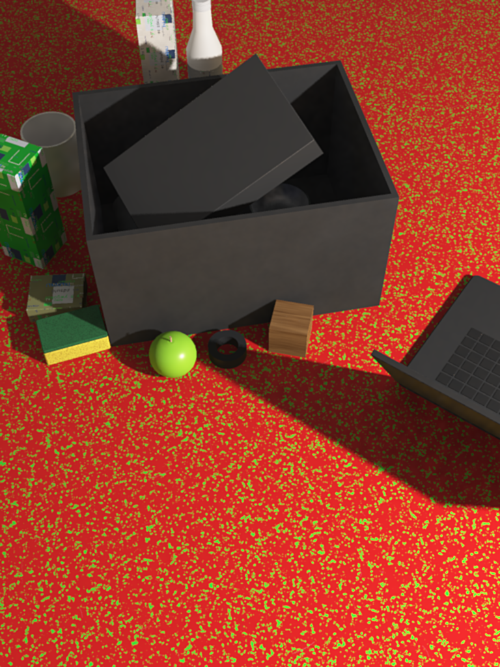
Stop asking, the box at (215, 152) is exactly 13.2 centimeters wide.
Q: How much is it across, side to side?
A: 13.2 centimeters
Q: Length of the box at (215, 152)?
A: roughly 21.4 centimeters
